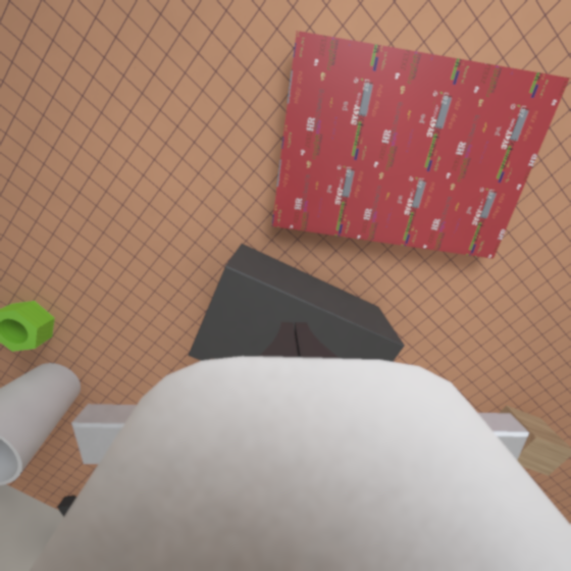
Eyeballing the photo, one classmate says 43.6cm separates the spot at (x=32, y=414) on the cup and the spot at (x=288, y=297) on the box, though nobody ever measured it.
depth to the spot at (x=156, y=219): 23.4cm
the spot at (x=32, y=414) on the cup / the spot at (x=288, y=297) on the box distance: 23.9cm
